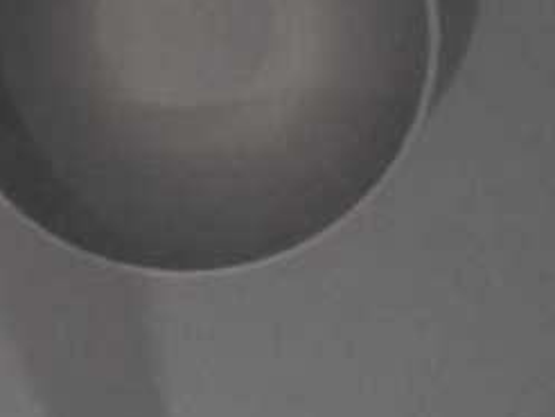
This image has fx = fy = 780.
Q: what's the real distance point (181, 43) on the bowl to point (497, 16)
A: 11.9 centimetres.
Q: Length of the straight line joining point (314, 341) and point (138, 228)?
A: 12.8 centimetres.
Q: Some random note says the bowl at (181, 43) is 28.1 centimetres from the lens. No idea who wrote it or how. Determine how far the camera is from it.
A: 29.8 centimetres.
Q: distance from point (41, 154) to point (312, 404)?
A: 21 centimetres.
